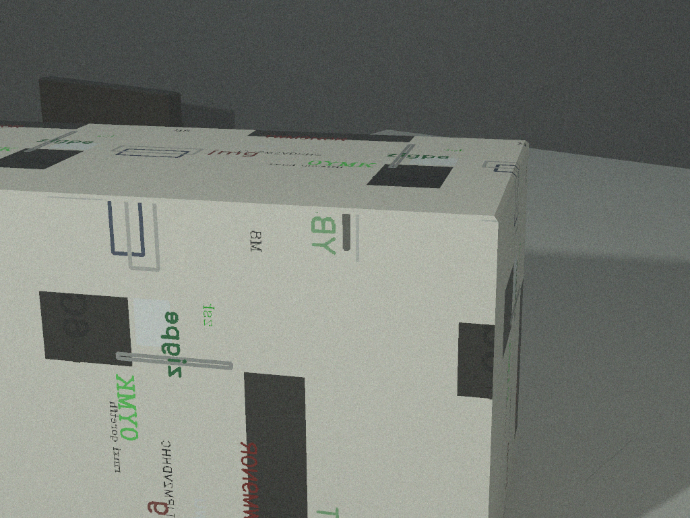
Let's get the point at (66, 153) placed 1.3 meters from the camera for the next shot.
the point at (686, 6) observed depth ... 2.778 meters
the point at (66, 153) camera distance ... 0.235 meters
